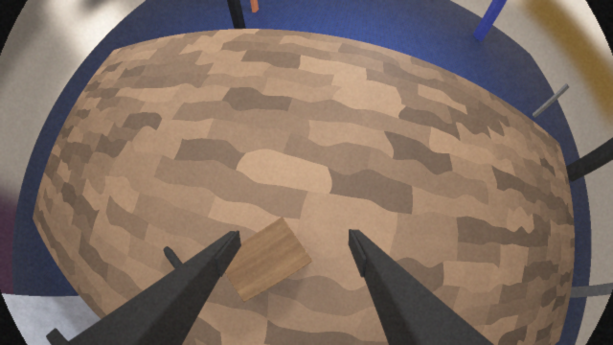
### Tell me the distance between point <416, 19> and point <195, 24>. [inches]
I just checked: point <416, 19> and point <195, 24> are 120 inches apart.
120 inches

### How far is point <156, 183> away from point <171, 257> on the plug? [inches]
5.4 inches

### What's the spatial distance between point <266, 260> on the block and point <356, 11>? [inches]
113.5 inches

